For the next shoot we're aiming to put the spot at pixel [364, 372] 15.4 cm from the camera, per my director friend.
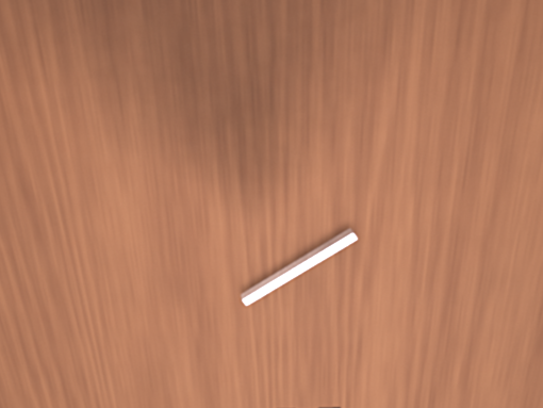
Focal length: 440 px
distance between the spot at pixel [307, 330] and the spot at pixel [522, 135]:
12.2 cm
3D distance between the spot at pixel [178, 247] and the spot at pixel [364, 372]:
10.9 cm
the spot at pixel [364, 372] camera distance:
21.2 cm
